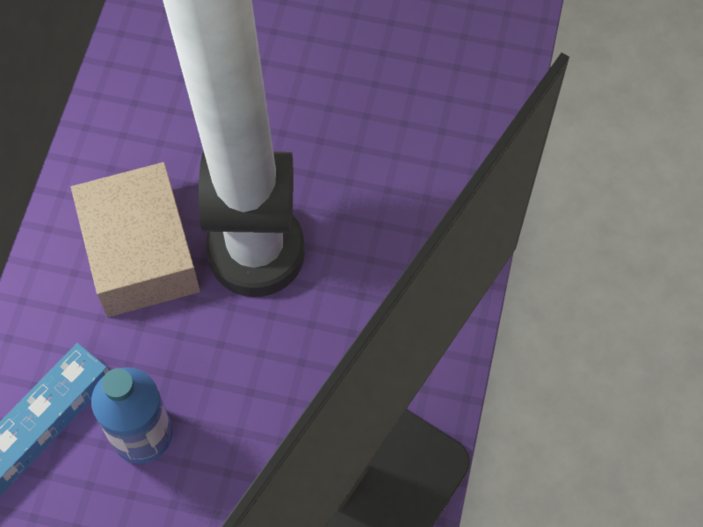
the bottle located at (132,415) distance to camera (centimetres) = 130.2
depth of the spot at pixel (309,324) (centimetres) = 148.5
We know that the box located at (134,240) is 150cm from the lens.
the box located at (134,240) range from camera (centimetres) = 150
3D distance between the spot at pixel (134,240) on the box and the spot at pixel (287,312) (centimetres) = 19.9
